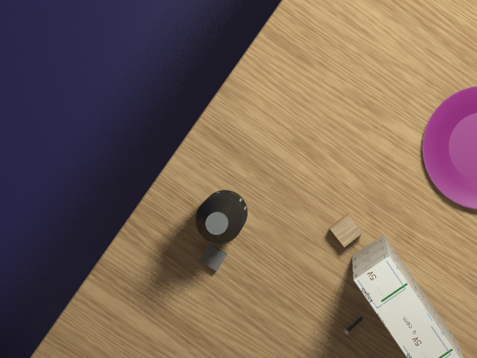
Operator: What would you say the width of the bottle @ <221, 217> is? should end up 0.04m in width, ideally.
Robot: about 0.06m
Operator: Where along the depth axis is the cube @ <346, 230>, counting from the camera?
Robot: about 2.73m
